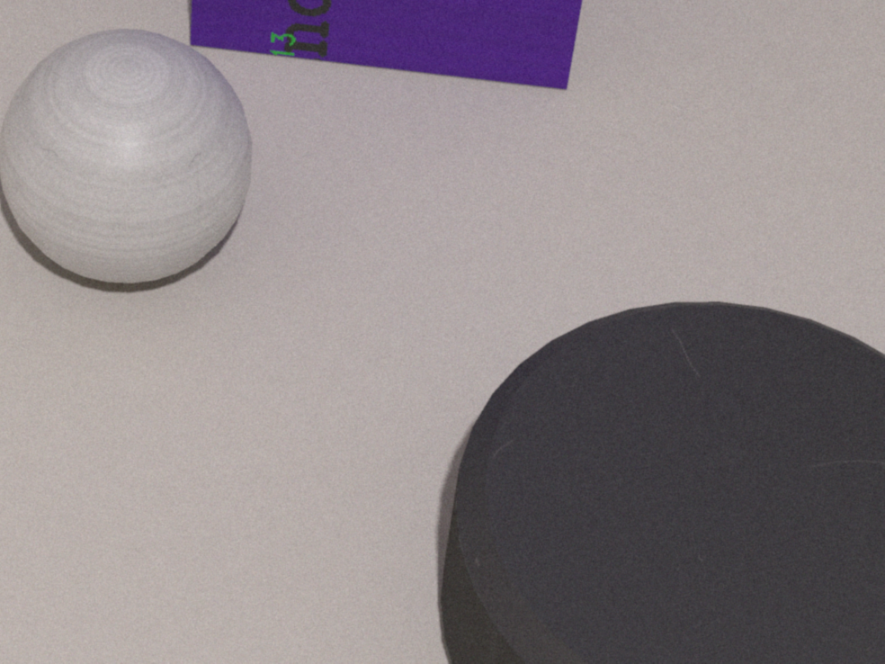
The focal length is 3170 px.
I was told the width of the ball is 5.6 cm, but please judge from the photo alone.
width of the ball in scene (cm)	4.2
